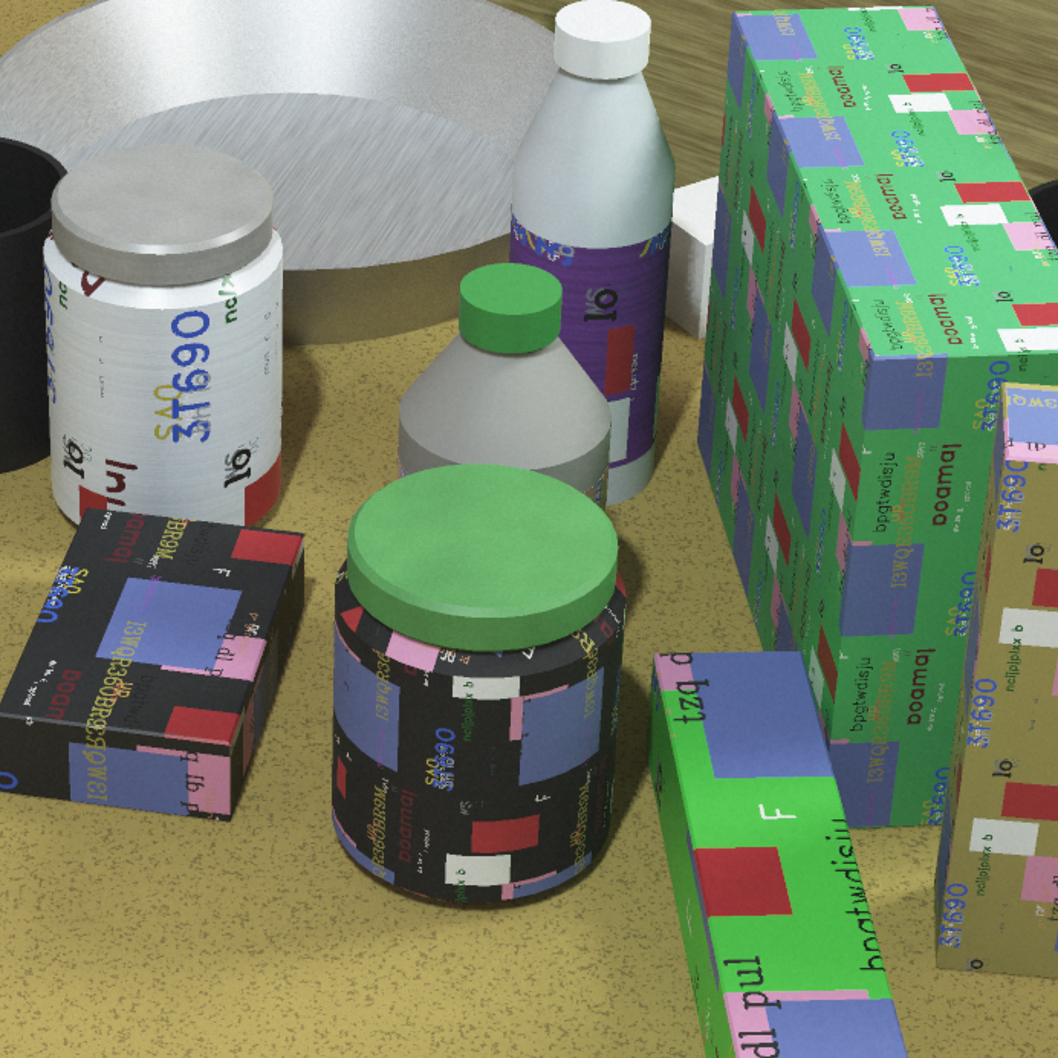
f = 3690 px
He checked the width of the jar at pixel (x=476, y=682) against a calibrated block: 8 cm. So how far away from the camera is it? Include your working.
Real size = 8.0 cm (as stated)
Endpoints: (334, 680), (620, 687)
Apparent size = √((620 − 334)² + (687 − 680)²) = 286 px
Distance = focal length × real size / apparent size = 3690 × 8.0 / 286 = 103.2 cm
